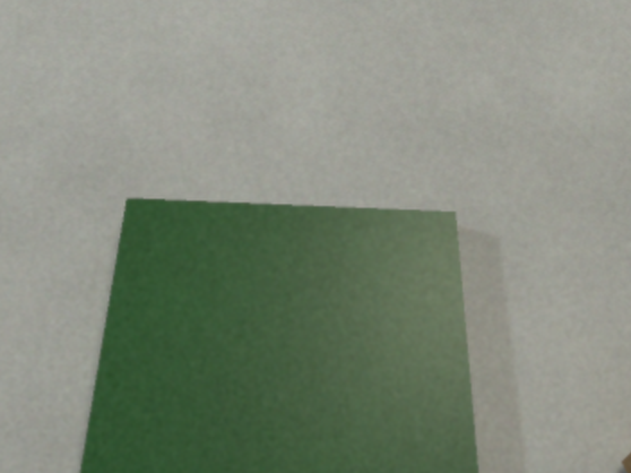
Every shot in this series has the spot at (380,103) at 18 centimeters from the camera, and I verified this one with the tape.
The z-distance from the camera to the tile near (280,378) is 14 centimeters.
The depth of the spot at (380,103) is 18 centimeters.
